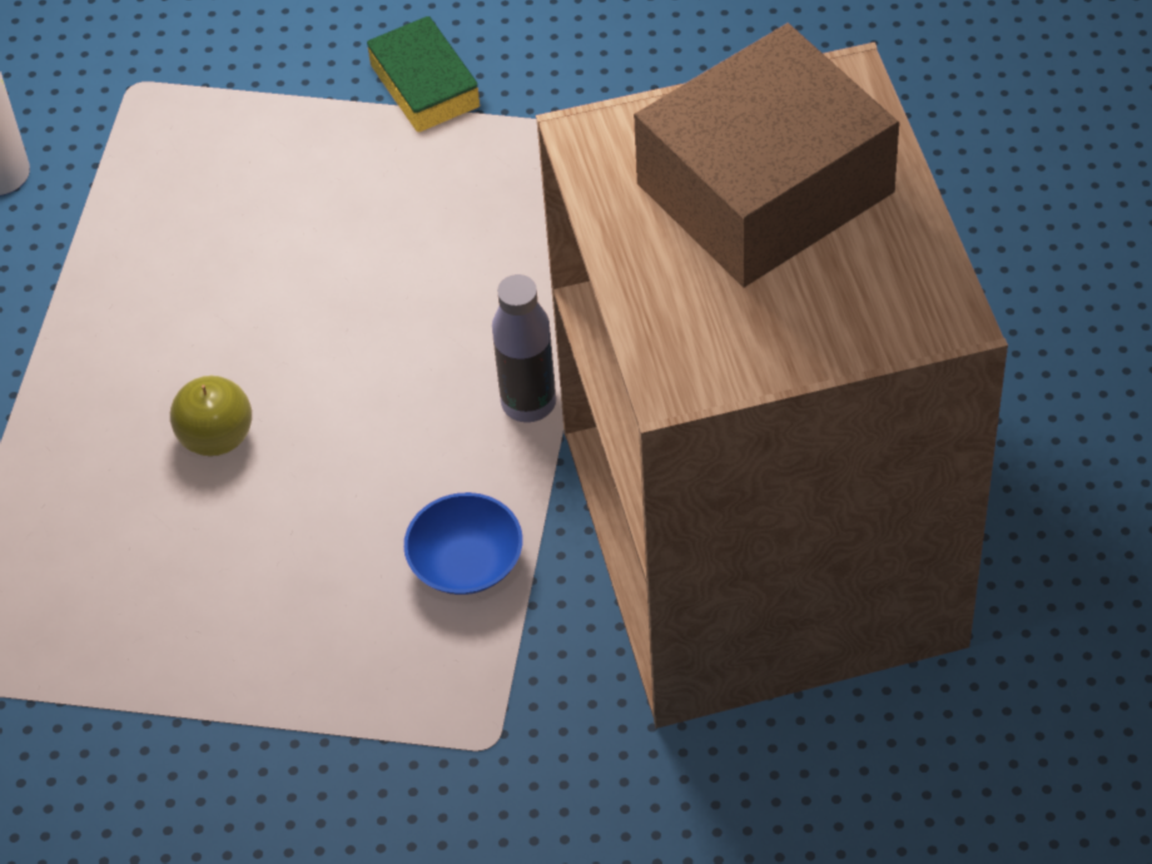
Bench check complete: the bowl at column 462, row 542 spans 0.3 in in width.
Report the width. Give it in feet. 0.3 in can't be right. It looks like about 0.3ft.
